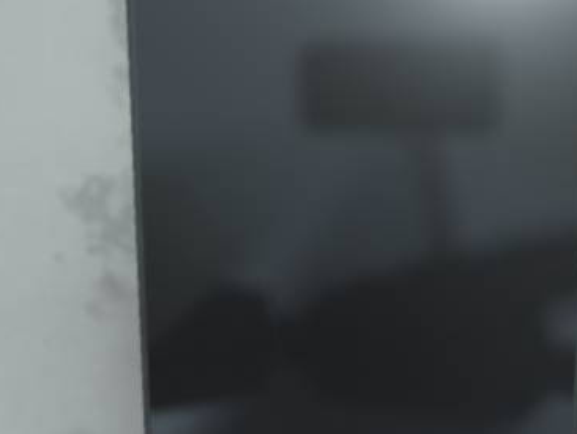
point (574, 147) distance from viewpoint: 11.5cm
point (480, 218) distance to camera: 11.9cm
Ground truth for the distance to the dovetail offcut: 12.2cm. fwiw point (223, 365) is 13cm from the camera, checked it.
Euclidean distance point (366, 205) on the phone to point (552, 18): 4.1cm
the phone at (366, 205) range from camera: 12.2cm
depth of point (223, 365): 13cm
